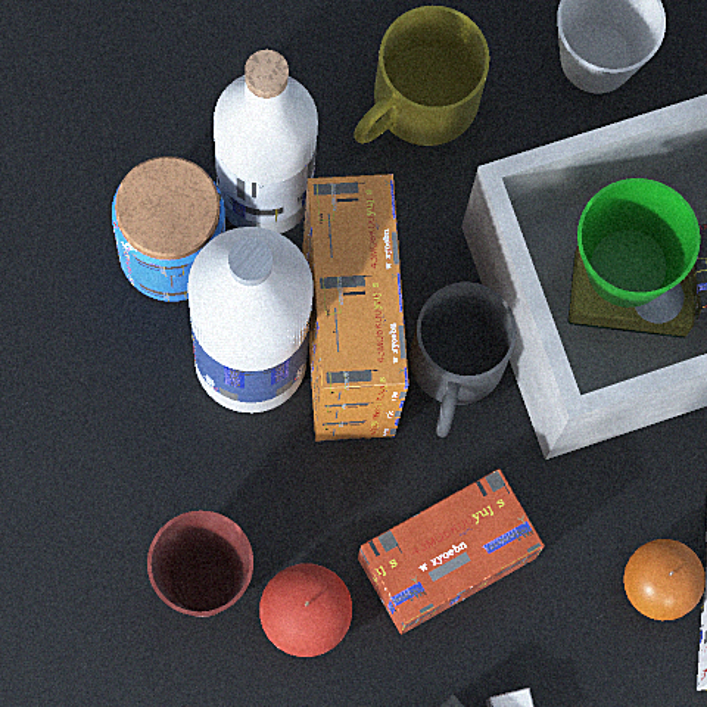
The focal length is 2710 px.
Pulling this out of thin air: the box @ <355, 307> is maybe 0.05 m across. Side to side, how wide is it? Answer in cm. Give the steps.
Depth ≈ 194.4 cm
Opposite edges: (311, 310), (400, 304)
Size in the image = √((400 − 311)² + (310 − 304)²) = 89 px
Real size = depth × size in the image ÷ focal length = 194.4 × 89 ÷ 2710 = 6.4 cm
